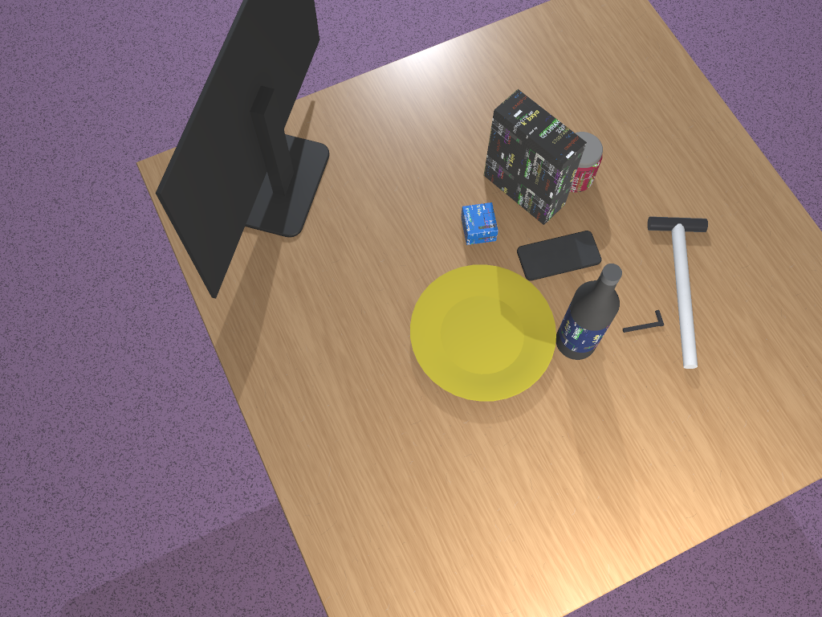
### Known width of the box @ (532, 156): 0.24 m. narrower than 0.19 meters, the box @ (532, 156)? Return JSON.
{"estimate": false}

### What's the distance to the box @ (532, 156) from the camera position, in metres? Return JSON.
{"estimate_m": 1.96}

